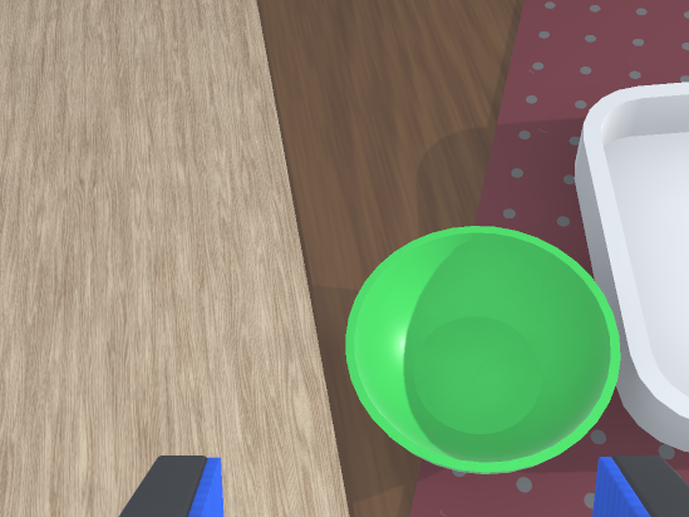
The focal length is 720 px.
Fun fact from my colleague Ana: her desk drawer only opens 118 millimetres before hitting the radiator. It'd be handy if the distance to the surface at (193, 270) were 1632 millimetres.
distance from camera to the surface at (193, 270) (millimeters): 1400
